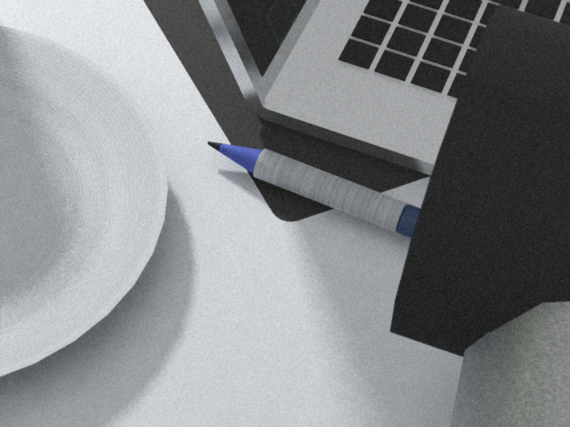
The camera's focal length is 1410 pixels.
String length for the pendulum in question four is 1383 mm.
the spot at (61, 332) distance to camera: 580 mm
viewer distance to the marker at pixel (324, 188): 645 mm
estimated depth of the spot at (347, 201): 642 mm
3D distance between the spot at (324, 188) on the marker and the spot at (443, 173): 349 mm
